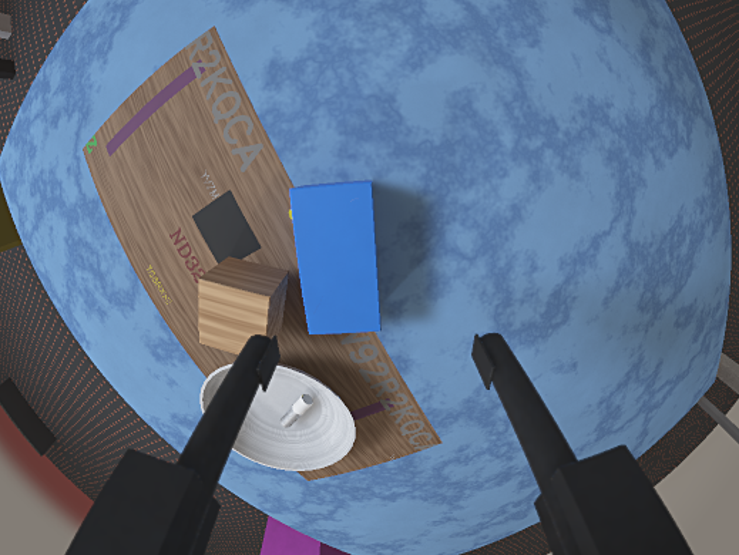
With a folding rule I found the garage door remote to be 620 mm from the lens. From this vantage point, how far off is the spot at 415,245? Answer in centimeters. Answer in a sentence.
It's 25.4 centimetres away.

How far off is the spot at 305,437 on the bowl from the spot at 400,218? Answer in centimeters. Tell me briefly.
Straight line: 26.9 centimetres.

